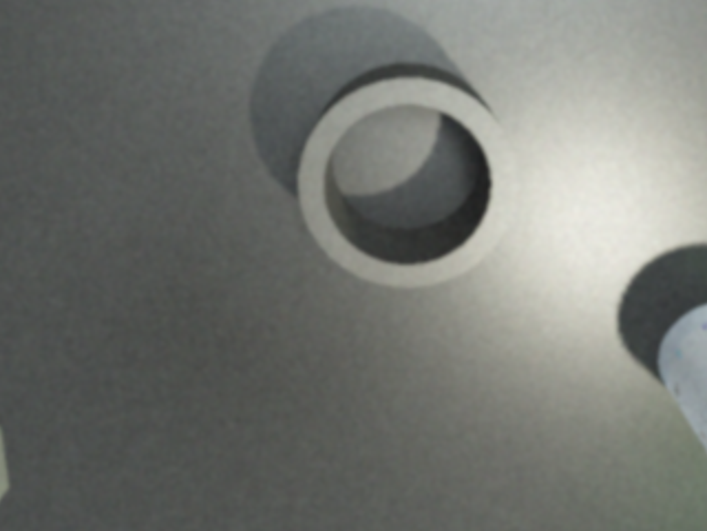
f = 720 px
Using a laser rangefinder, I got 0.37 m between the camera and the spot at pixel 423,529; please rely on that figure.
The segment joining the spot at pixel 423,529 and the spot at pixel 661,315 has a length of 0.16 m.
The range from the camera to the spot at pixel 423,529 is 0.37 m.
